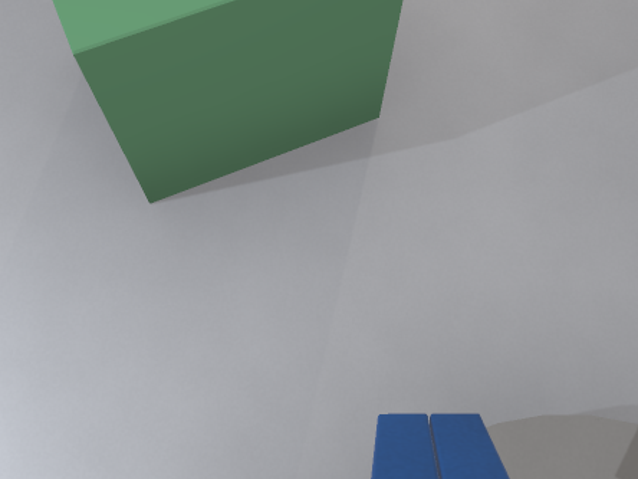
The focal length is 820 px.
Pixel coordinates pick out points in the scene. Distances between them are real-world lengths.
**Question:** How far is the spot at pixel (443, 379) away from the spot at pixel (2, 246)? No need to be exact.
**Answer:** approx. 0.11 meters

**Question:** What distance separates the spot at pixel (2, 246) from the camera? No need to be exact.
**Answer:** approx. 0.2 meters

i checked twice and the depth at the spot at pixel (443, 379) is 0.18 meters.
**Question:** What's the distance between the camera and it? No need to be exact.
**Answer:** 0.18 meters

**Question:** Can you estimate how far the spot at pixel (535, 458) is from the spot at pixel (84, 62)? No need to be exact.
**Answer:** approx. 0.11 meters

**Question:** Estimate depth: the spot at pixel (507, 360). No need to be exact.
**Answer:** approx. 0.18 meters

